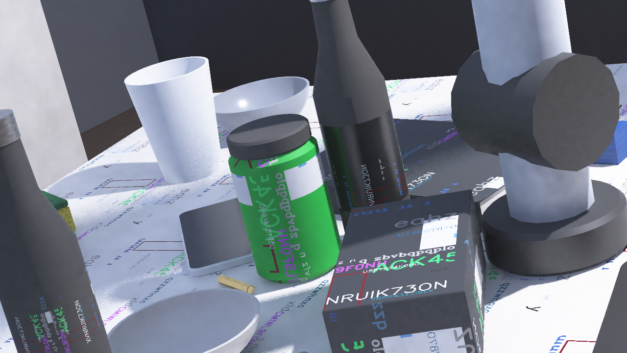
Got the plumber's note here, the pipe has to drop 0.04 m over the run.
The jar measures 0.07 m across.
